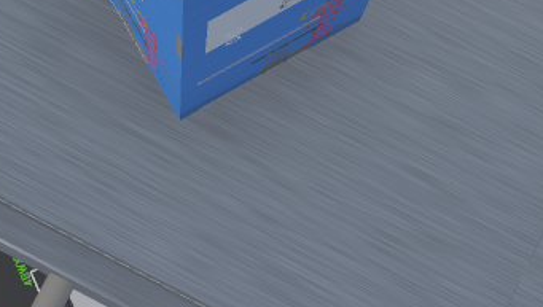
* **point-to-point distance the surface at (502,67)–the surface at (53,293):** 166 mm.
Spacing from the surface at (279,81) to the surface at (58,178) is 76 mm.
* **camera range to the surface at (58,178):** 516 mm.
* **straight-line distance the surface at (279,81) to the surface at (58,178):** 76 mm.
